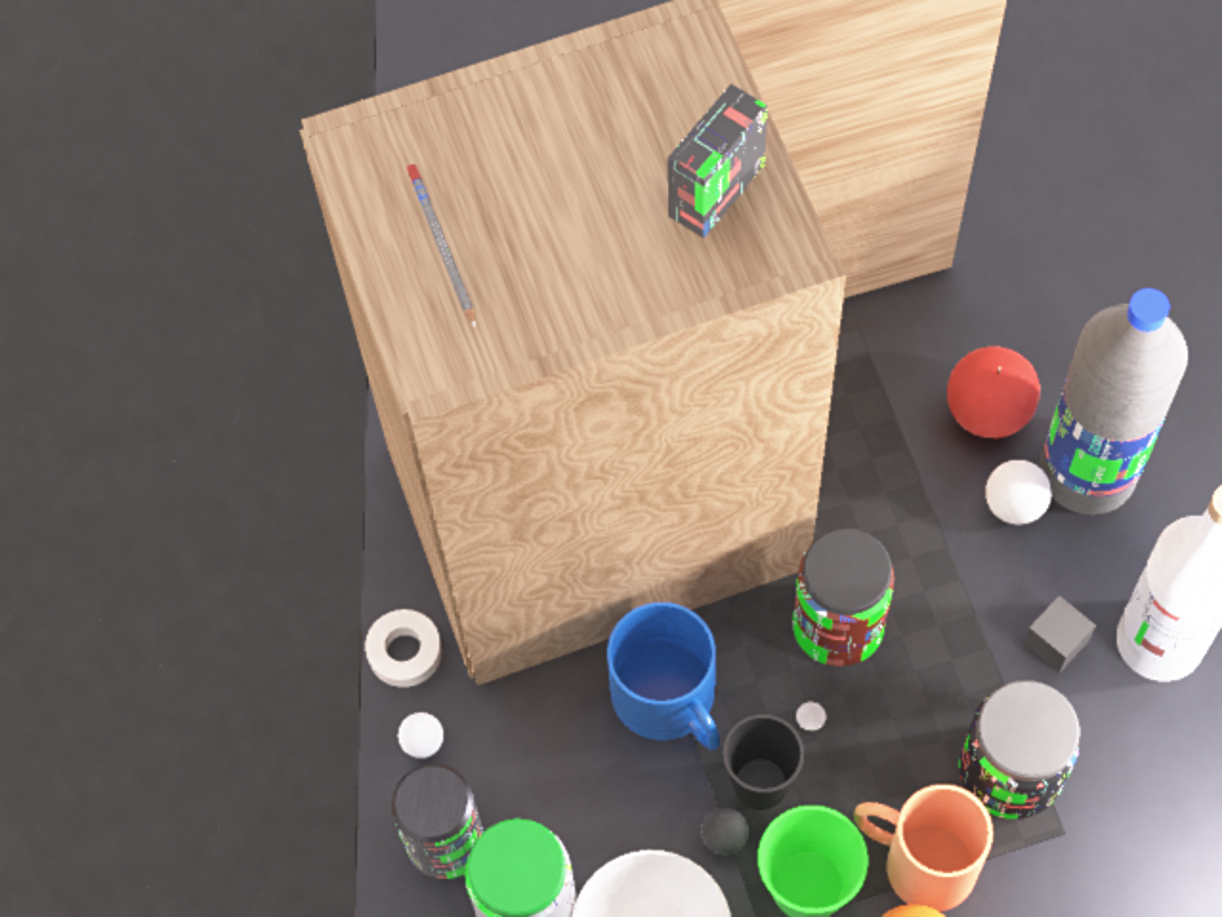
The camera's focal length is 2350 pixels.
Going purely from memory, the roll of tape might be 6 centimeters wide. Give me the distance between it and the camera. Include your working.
Actual size ≈ 6.3 cm
Endpoints: (368, 660), (437, 637)
Apparent size = √((437 - 368)² + (660 - 637)²) = 73 px
Depth = focal length · actual size / apparent size = 2350 · 6.3 / 73 = 202.8 cm
